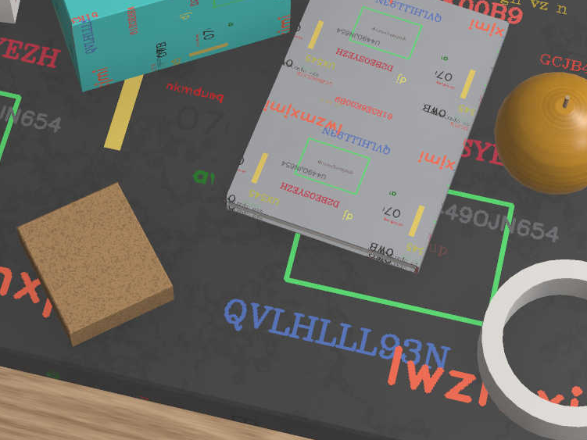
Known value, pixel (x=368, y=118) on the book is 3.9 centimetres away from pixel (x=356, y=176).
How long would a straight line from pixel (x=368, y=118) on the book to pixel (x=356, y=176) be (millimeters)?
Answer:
39 mm
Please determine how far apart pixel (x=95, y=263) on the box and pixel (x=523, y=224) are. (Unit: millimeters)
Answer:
249 mm
